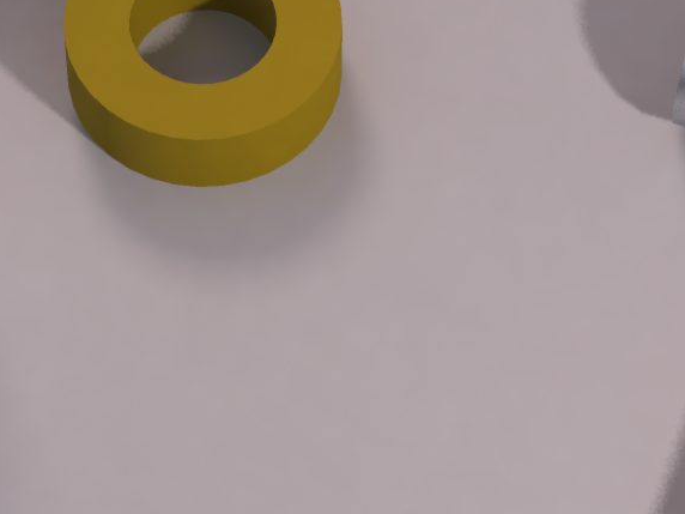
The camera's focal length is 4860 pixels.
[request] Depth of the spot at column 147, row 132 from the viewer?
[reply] Around 41 in.
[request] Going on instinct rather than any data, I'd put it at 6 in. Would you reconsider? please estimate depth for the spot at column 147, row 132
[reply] Around 41 in.
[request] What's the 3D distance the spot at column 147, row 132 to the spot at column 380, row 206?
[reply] Around 2 in.
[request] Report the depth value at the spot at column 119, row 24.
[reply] Around 41 in.
